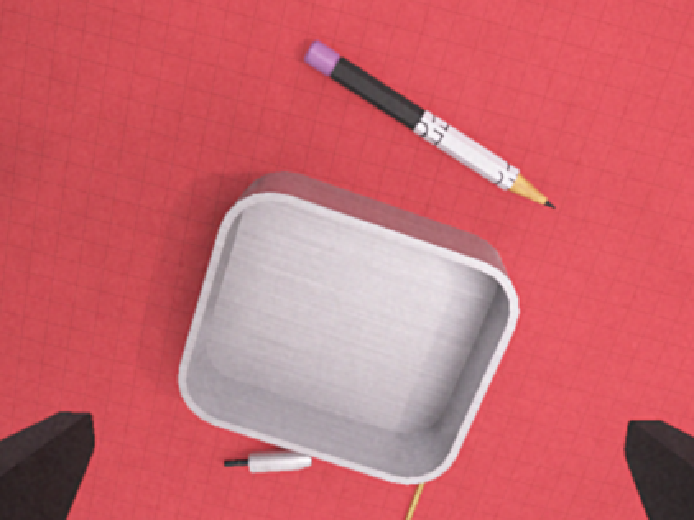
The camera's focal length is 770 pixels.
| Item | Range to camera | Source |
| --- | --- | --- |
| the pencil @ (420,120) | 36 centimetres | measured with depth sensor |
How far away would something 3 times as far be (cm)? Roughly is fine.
108 centimetres.
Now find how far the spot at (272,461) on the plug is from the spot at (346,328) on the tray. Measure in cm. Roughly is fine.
9 centimetres.
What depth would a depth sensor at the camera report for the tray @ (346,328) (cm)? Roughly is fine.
40 centimetres.
